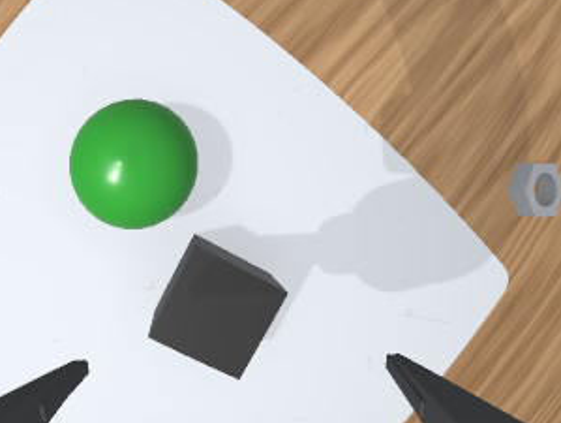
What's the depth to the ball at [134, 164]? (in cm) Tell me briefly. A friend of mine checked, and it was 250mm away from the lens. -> The camera sees the ball at [134, 164] at a depth of 25 centimetres.
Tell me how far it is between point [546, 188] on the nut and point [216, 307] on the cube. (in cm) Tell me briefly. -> From point [546, 188] on the nut to point [216, 307] on the cube it is 34.5 centimetres.
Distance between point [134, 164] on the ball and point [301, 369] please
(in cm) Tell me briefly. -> A string stretched from point [134, 164] on the ball to point [301, 369] would measure 22.8 centimetres.
